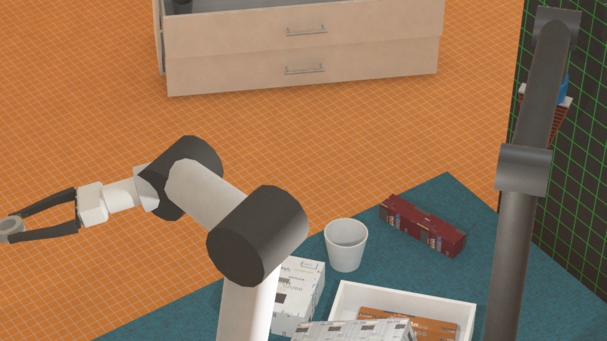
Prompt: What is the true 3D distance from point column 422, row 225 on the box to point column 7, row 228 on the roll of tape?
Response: 0.9 m

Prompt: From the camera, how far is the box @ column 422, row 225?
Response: 3.03 m

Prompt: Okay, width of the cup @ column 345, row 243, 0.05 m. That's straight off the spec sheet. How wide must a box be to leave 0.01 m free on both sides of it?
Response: 0.07 m

